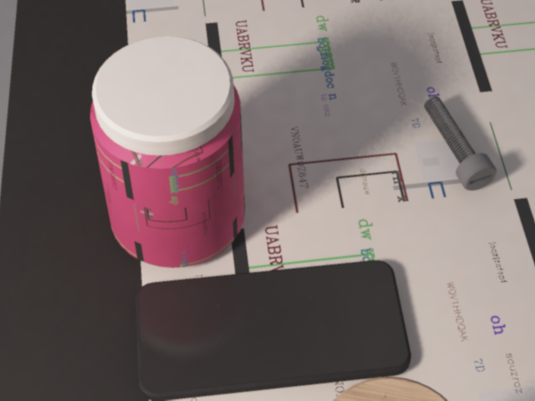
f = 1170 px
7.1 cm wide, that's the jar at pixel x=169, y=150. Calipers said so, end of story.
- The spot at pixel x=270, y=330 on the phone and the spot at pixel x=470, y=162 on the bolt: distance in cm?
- I get 15 cm.
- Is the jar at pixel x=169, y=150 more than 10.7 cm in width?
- no
